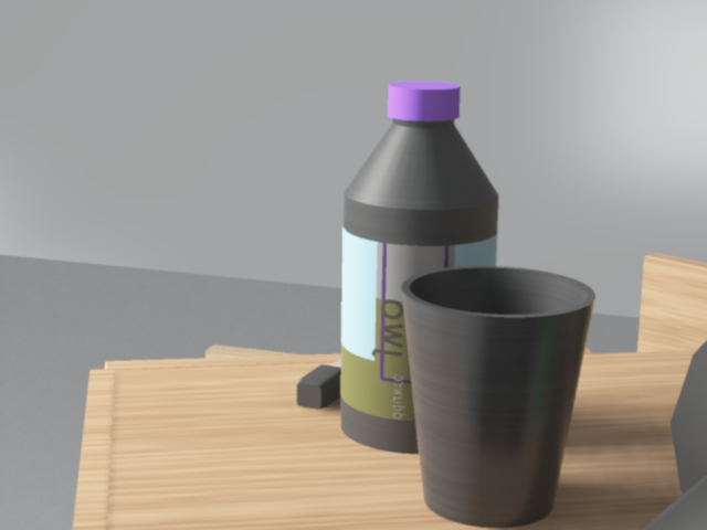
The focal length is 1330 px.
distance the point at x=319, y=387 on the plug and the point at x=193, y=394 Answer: 65 mm
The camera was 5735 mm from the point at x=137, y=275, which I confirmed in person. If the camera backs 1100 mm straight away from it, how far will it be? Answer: 6835 mm
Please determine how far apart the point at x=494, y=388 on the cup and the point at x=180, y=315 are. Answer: 4747 mm
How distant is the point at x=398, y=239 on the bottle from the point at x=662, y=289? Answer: 417 mm
